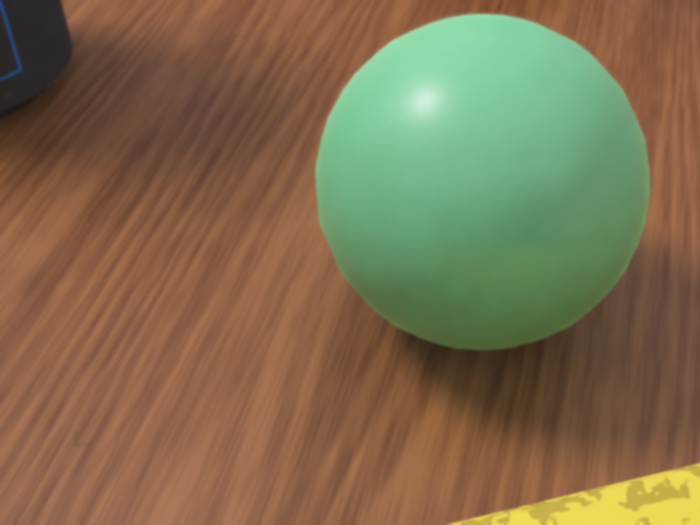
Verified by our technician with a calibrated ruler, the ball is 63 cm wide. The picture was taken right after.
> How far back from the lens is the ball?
189 millimetres
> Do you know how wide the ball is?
I think there's been a mix-up: it looks like 63 millimetres, not 63 cm.
